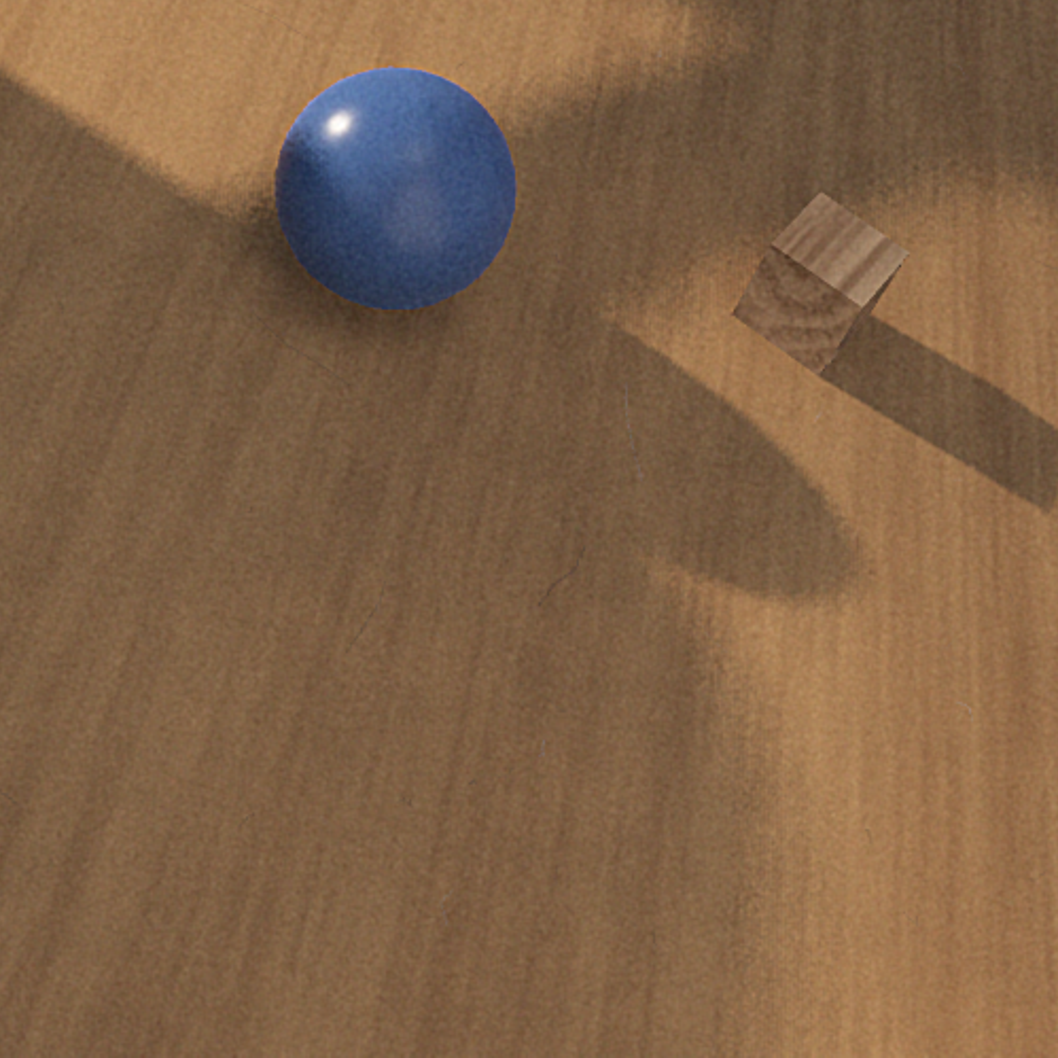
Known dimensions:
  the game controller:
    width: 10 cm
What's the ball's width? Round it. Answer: 4 cm.
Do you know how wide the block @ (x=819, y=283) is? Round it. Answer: 2 cm.
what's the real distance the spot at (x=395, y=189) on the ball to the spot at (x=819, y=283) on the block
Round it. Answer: 9 cm.
